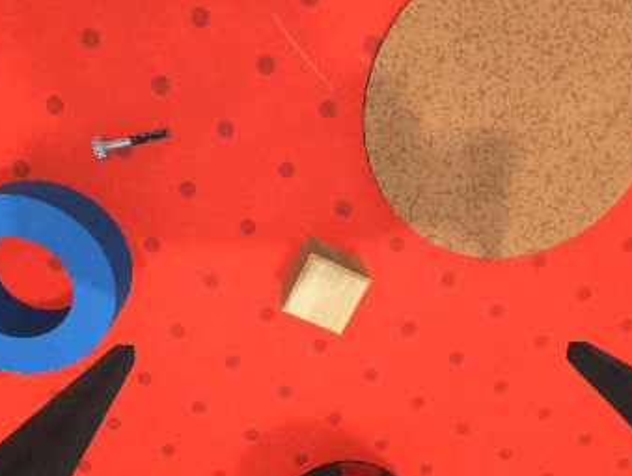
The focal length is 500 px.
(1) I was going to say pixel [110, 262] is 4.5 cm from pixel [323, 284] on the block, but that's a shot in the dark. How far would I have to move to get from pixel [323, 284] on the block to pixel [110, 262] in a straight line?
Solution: 6.3 cm
